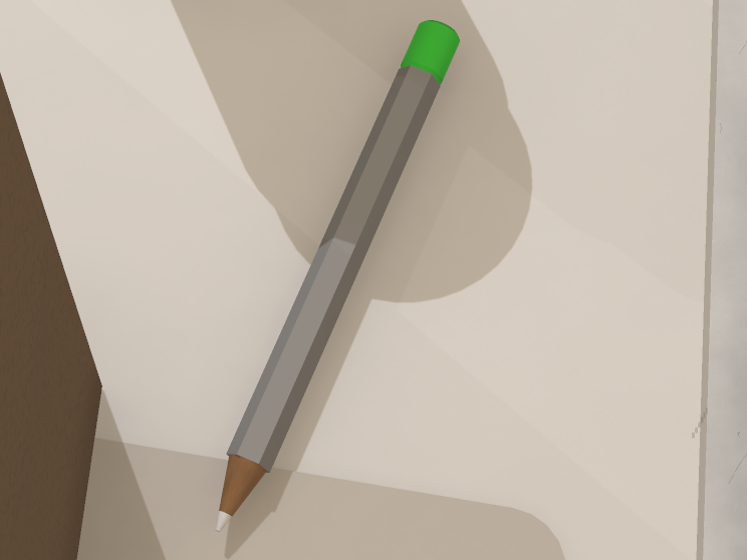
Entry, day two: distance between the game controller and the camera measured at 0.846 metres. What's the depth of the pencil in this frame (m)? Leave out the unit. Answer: 0.453
